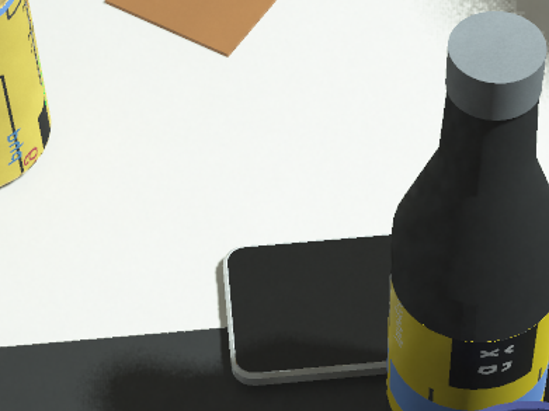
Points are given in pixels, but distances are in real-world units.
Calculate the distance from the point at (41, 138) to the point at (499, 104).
About 320mm
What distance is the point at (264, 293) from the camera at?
About 775mm
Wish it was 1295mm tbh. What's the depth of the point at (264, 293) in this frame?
About 775mm
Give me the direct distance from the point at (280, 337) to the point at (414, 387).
About 105mm
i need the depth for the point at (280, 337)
About 762mm
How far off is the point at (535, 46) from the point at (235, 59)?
About 328mm
